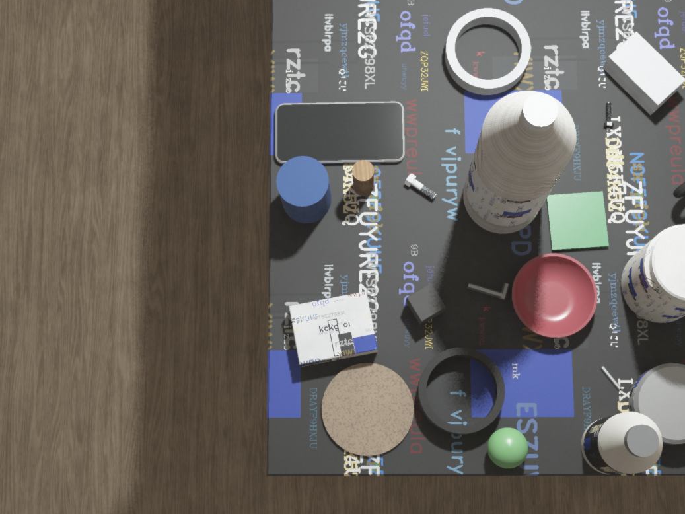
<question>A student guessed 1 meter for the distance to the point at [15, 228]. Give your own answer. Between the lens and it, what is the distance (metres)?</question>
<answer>2.1 meters</answer>
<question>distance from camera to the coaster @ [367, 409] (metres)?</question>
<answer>1.29 meters</answer>
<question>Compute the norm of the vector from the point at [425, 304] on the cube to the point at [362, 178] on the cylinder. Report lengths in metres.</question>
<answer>0.15 meters</answer>
